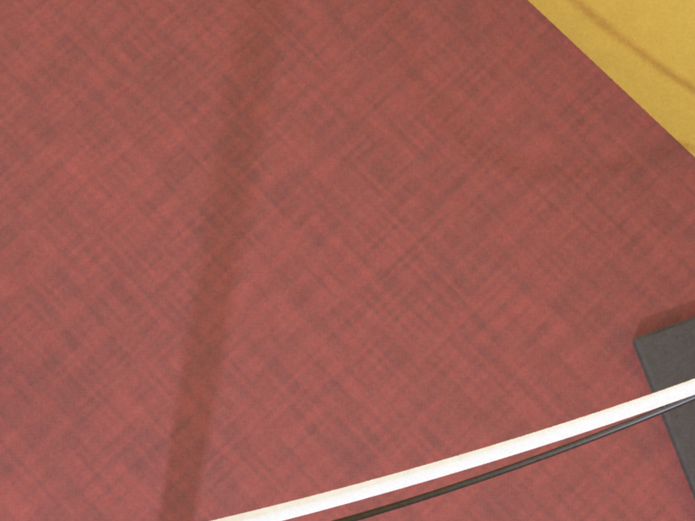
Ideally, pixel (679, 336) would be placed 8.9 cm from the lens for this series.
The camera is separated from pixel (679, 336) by 93.1 cm.
